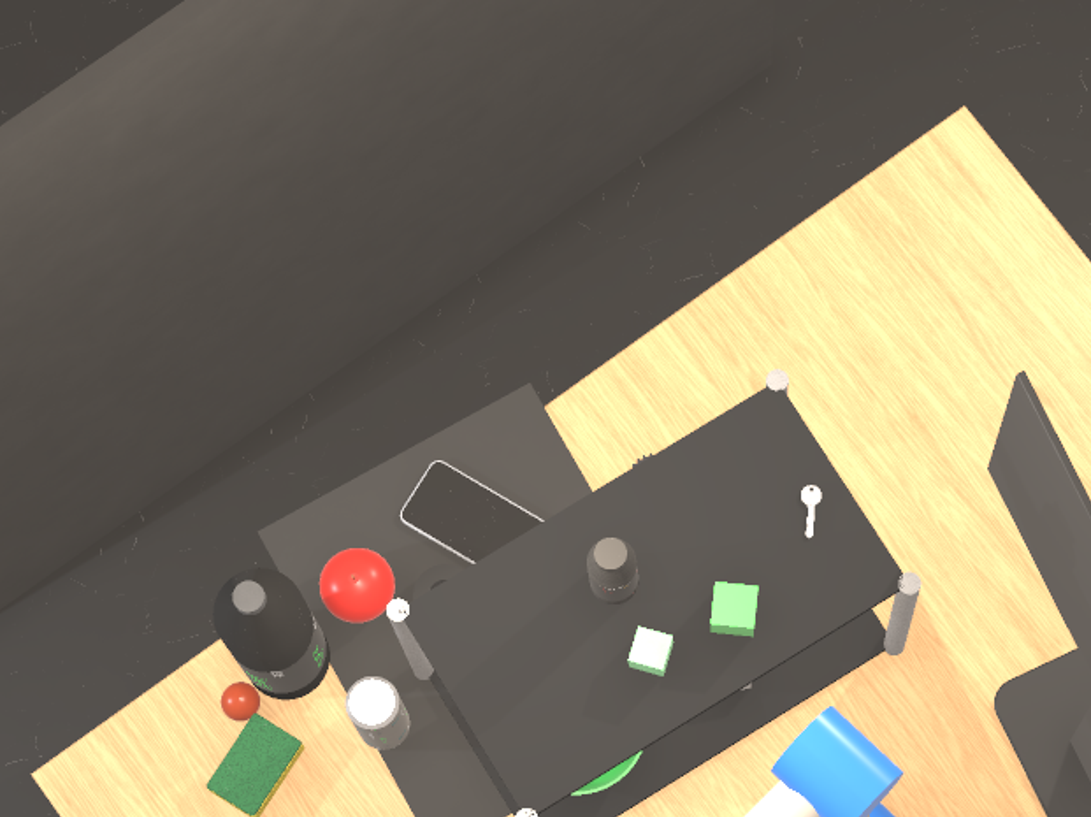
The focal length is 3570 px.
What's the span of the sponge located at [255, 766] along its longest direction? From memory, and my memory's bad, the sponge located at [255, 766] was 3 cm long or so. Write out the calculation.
Depth ≈ 359.3 cm
Endpoints: (230, 804), (280, 728)
Apparent size = √((280 − 230)² + (804 − 728)²) = 91 px
Actual size = depth × apparent size ÷ focal length = 359.3 × 91 ÷ 3570 = 9.2 cm
